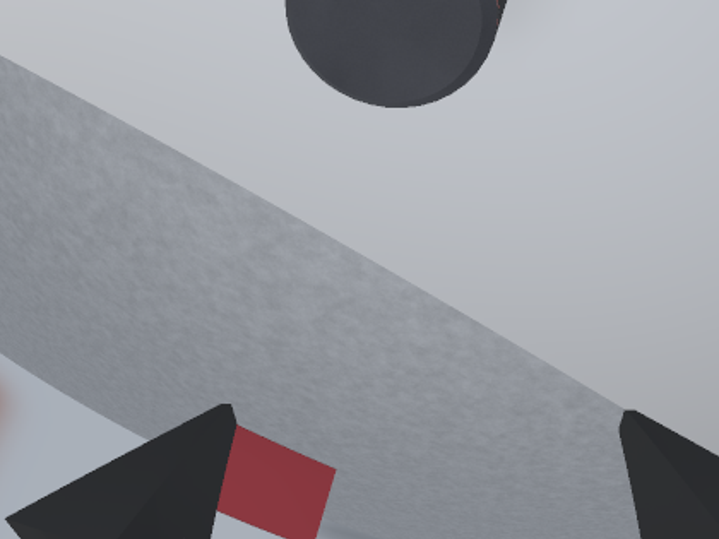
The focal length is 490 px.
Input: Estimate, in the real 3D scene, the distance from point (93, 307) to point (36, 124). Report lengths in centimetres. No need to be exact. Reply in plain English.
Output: About 112 centimeters apart.
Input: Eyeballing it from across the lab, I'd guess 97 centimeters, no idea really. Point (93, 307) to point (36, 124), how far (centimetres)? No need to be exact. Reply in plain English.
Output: About 112 centimeters.
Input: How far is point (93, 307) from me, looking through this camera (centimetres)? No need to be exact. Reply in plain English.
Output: 228 centimeters from the camera.
